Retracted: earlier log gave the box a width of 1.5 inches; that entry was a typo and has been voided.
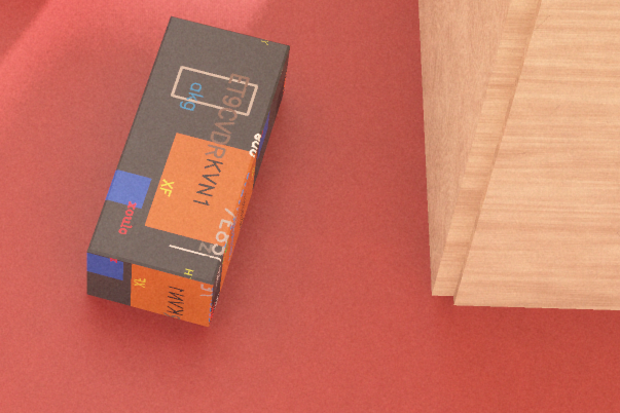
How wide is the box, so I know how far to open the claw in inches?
1.7 inches
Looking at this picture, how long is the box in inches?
4 inches
